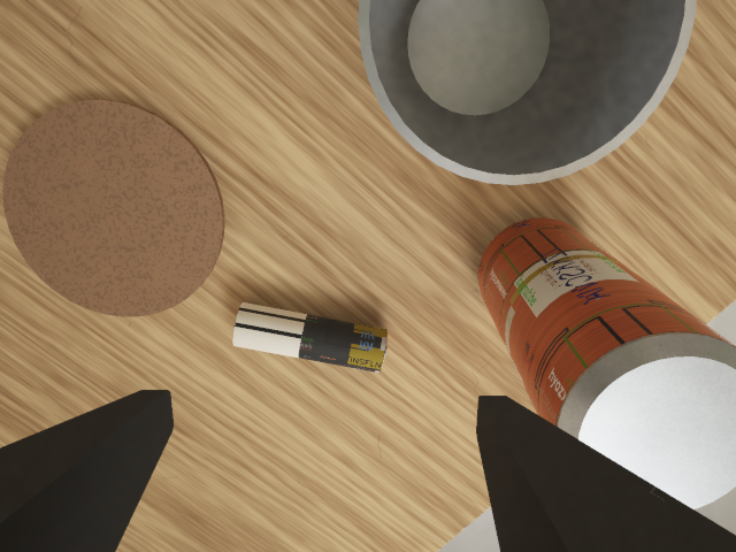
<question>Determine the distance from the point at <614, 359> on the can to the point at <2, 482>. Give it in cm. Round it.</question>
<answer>approximately 12 centimeters</answer>
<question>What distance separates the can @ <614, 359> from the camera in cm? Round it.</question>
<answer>approximately 13 centimeters</answer>
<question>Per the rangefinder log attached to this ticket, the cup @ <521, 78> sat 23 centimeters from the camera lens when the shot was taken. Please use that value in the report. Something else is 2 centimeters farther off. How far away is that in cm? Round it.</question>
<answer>25 centimeters</answer>
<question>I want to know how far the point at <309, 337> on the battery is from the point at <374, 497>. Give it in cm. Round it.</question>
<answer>approximately 11 centimeters</answer>
